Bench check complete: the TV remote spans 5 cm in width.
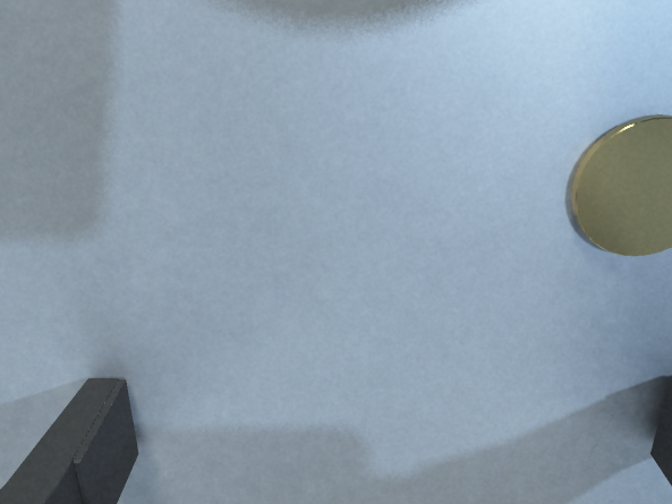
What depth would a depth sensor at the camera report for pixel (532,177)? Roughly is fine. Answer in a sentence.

Measured from the camera, pixel (532,177) is 9 cm away.

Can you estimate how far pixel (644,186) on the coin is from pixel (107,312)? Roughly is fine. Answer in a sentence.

The direct distance between pixel (644,186) on the coin and pixel (107,312) works out to 9 cm.

